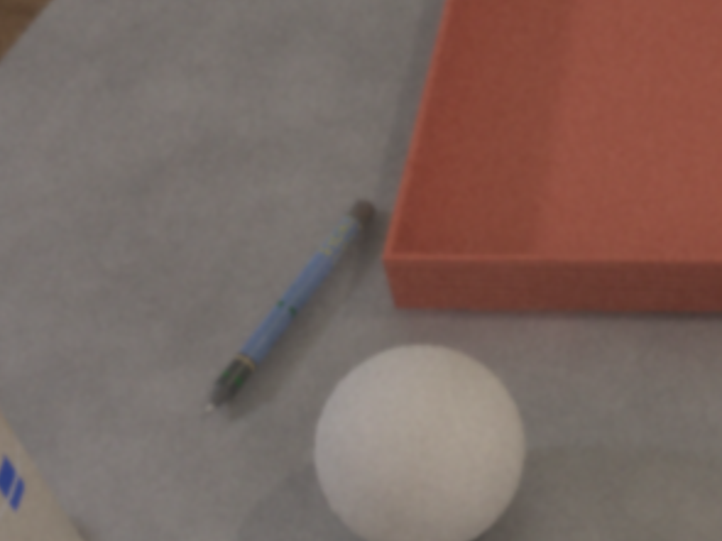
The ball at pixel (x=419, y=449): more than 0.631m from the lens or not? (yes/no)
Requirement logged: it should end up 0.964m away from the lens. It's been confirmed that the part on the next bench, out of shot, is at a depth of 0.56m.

No

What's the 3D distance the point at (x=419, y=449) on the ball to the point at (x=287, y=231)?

The distance is about 0.184m.

